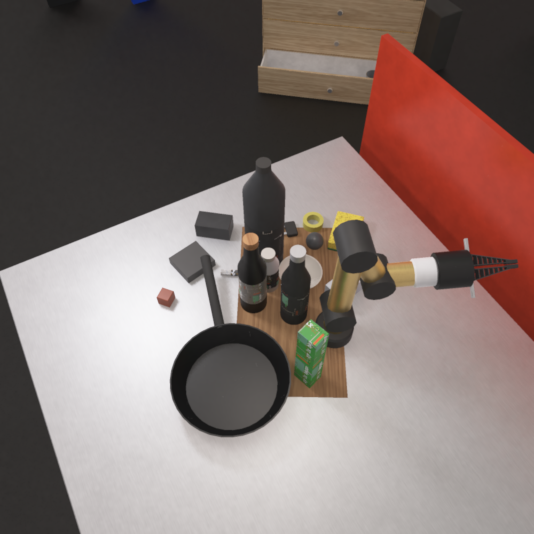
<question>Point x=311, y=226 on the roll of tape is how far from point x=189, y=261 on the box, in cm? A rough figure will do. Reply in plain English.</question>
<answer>Around 31 centimetres.</answer>
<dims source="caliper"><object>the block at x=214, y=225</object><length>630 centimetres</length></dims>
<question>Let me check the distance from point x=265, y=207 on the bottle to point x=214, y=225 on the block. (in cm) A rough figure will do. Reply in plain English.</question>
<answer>About 25 centimetres, straight-line.</answer>
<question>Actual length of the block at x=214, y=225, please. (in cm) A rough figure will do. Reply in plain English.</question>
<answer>It looks closer to 9 centimetres, so I'd double-check that 630 centimetres.</answer>
